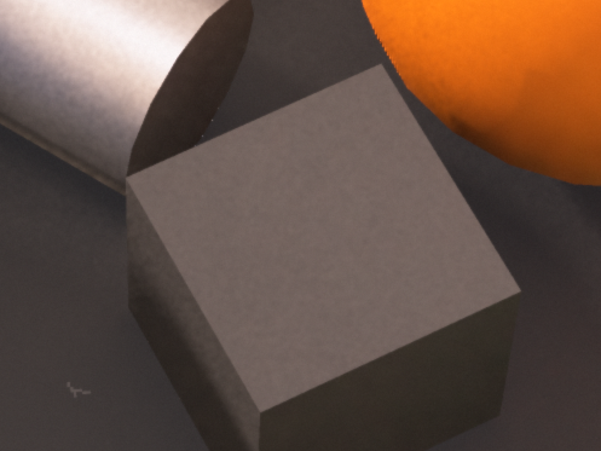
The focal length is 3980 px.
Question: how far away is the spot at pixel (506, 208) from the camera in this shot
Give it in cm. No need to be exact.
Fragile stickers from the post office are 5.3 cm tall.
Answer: 46 cm

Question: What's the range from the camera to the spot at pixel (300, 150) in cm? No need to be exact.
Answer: 43 cm

